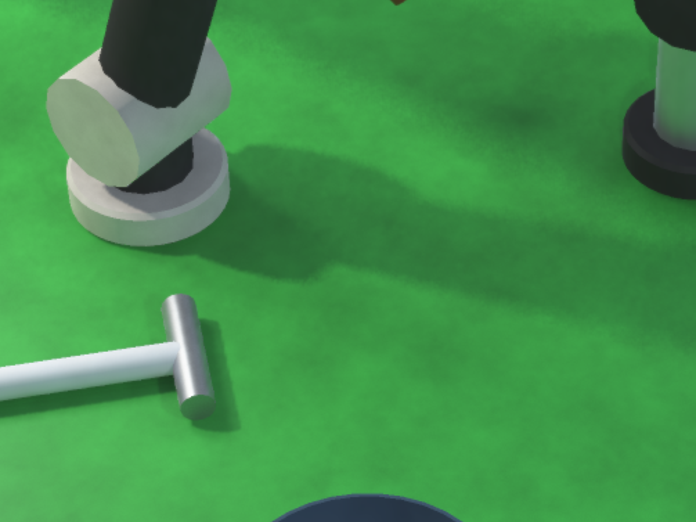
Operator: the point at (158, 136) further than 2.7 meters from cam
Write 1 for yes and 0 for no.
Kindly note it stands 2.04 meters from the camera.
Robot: 0
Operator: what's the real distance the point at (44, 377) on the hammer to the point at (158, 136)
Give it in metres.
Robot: 0.21 meters.
